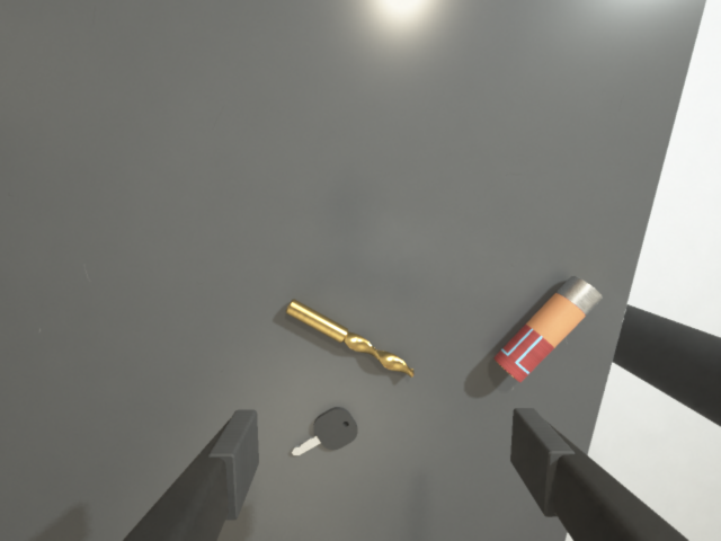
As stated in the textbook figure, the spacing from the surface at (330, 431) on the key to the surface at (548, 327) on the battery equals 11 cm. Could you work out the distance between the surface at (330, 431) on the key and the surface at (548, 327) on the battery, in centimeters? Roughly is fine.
The stated value is 11 cm.
